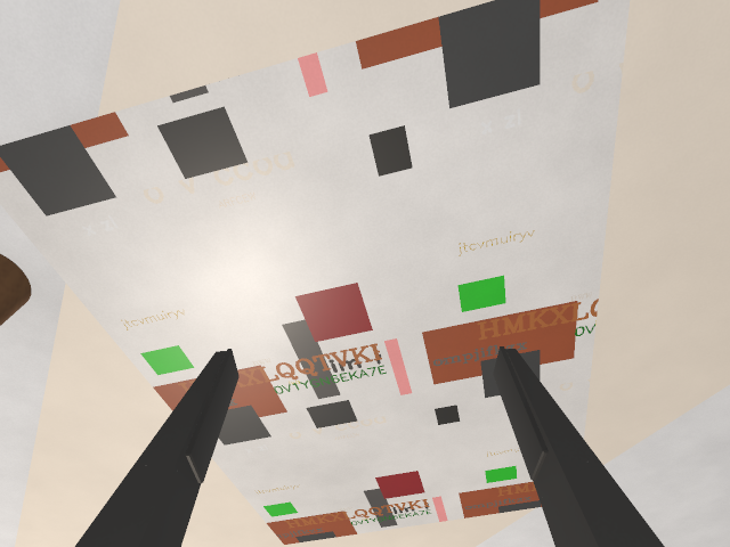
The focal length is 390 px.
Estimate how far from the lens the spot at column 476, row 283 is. ~16 centimetres
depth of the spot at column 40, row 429 ~21 centimetres
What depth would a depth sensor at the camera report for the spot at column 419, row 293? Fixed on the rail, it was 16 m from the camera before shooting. It looks closer to 16 centimetres, so I'd double-check that 16 m.
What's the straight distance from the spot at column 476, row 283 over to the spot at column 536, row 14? ~9 centimetres
